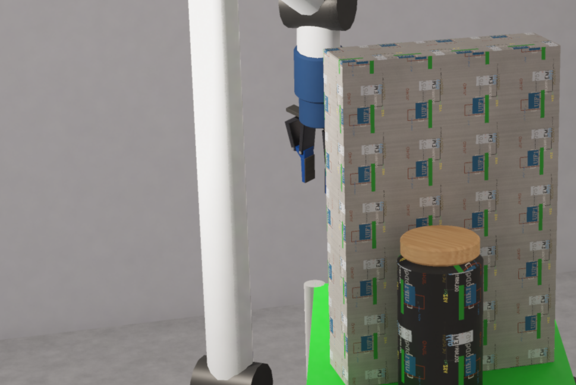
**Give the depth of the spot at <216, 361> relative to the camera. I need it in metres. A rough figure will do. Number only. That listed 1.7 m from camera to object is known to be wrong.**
2

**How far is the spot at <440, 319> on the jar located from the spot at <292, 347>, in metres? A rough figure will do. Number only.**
2.9

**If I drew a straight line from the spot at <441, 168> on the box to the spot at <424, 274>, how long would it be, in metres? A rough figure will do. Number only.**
0.1

